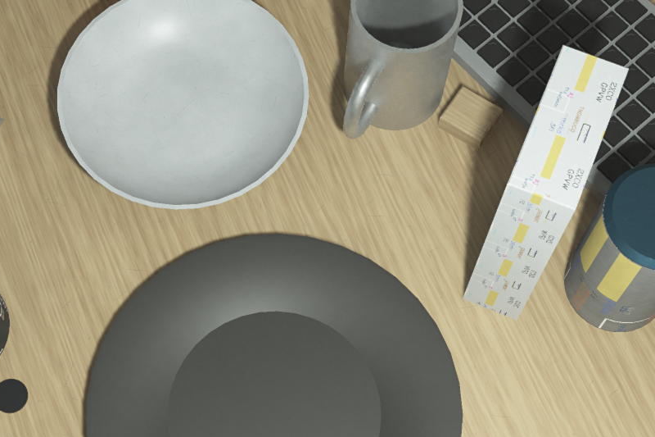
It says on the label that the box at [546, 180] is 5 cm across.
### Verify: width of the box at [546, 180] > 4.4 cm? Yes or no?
yes

